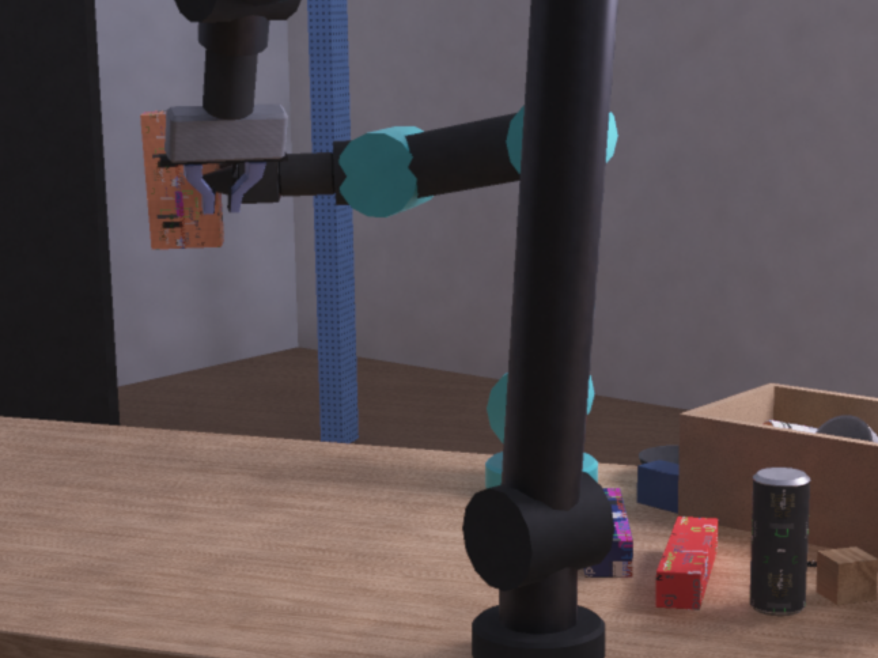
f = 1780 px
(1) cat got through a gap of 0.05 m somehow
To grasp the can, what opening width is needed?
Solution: Approximately 0.05 m
